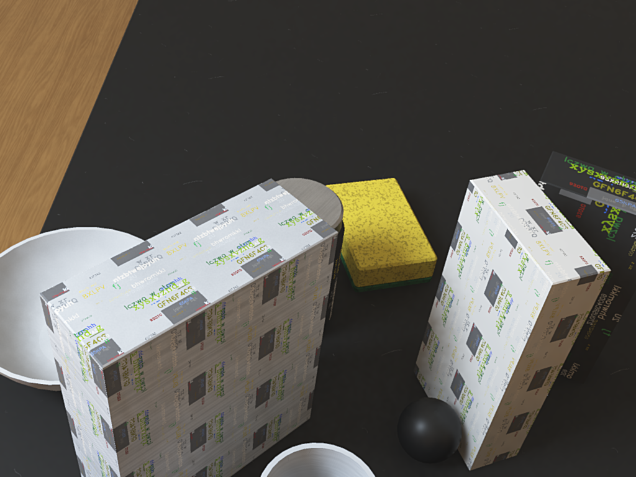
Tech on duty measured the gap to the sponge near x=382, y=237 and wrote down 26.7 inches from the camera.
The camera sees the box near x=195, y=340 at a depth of 15.9 inches.
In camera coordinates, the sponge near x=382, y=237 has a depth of 26.7 inches.
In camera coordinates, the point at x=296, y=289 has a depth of 17.6 inches.
